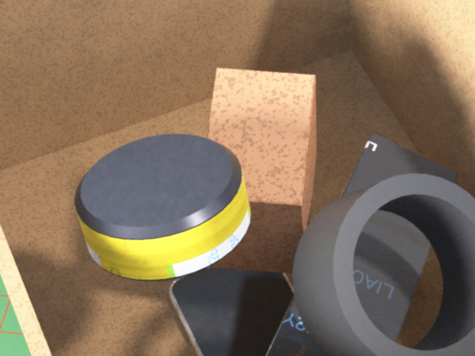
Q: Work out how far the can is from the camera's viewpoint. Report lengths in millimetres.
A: 640 millimeters
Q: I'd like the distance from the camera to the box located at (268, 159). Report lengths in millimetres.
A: 715 millimeters
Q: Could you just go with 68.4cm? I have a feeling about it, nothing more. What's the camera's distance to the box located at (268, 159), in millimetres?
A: 715 millimeters
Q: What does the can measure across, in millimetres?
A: 83 millimeters
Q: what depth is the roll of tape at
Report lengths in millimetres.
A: 678 millimeters
